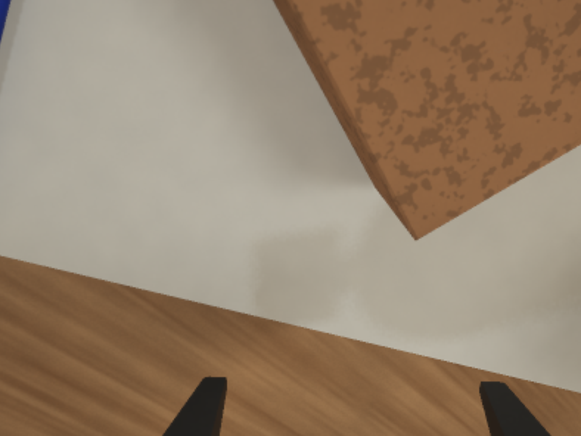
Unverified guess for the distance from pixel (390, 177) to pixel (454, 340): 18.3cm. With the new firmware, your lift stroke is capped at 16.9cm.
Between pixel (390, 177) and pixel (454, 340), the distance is 10.8cm.
